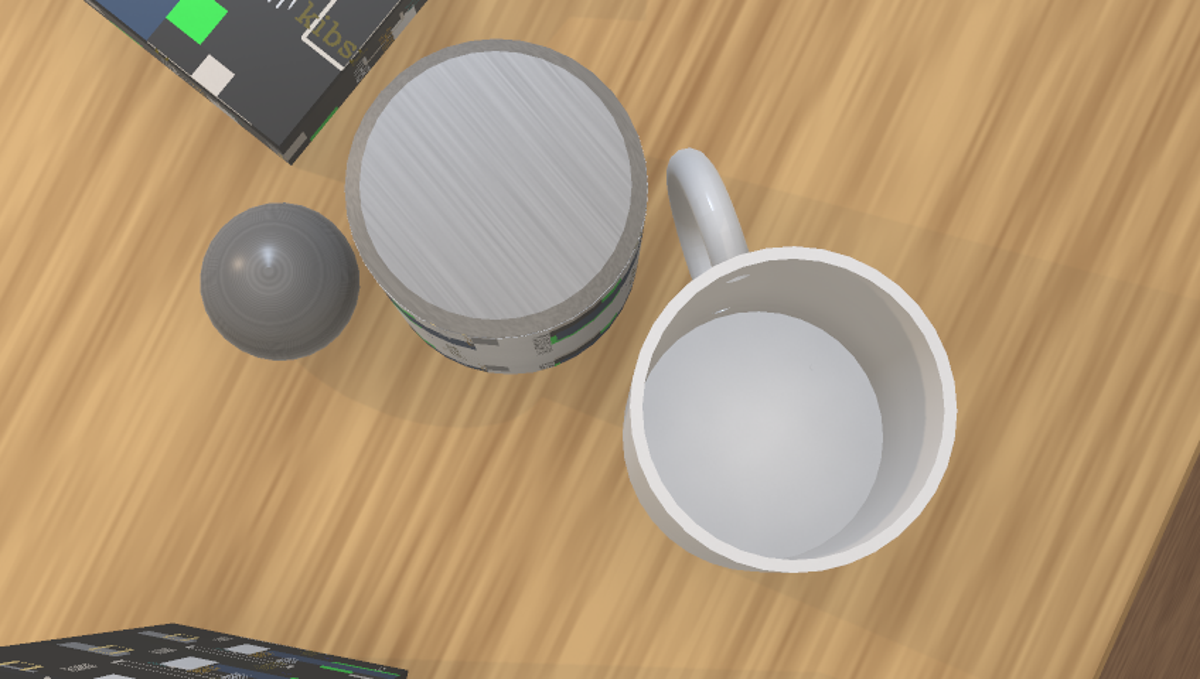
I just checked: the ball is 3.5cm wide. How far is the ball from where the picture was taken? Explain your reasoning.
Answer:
Actual size ~ 3.5 cm (from the question)
Opposite edges: (223, 225), (336, 338)
Size in the image = sqrt((336 - 223)**2 + (338 - 225)**2) = 160 px
Focal length ~ 2210 px
Distance from the camera = focal length * actual size / size in the image = 2210 * 3.5 / 160 = 48.3 cm
